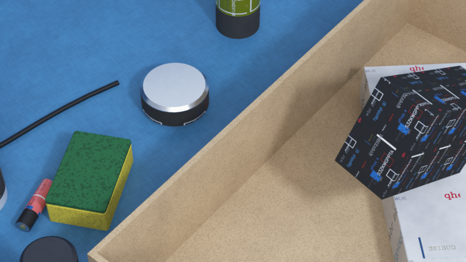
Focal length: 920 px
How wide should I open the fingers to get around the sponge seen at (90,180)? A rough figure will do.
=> roughly 8 cm
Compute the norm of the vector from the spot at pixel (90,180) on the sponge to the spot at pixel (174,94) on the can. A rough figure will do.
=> roughly 16 cm
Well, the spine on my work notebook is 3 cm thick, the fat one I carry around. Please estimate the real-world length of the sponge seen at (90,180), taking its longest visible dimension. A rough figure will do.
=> roughly 11 cm
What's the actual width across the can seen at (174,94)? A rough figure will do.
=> roughly 8 cm
